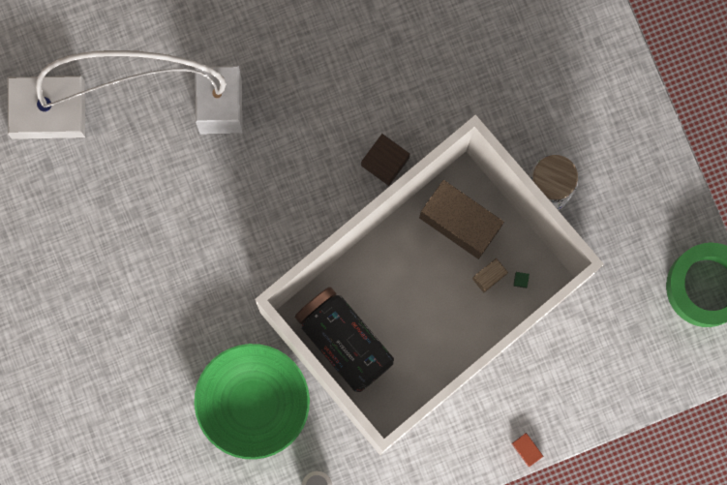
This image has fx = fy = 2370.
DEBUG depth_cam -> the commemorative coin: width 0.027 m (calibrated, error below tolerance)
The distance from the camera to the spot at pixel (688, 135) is 4 m.
